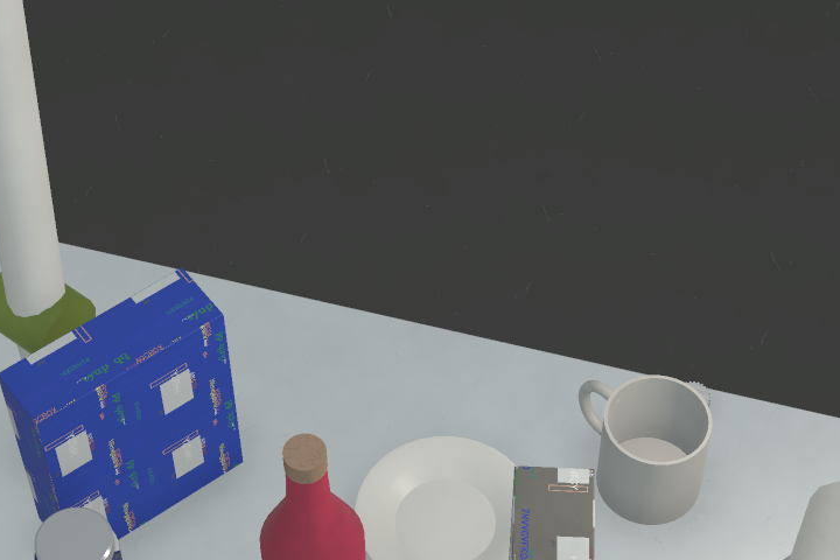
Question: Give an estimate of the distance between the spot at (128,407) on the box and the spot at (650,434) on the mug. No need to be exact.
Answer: ~45 cm.

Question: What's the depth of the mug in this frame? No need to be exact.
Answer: ~174 cm.

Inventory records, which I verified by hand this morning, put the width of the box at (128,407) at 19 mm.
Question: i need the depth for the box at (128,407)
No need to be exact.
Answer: ~158 cm.

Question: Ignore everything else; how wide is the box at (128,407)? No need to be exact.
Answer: Roughly 19 cm. The 19 mm figure must have the wrong number or unit.

